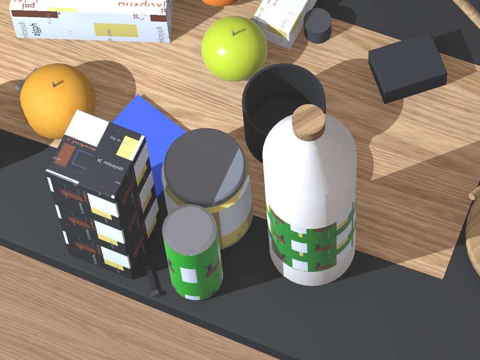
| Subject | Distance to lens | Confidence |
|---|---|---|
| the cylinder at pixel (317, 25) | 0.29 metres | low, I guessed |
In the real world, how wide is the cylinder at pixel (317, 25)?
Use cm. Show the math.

Distance: about 251.7 cm
Opposite edges: (303, 25), (331, 25)
Size in pixels = 331 - 303 = 28 px
Focal length: about 2400 px
Physical size = distance * size in pixels / focal length = 251.7 * 28 / 2400 = 2.9 cm
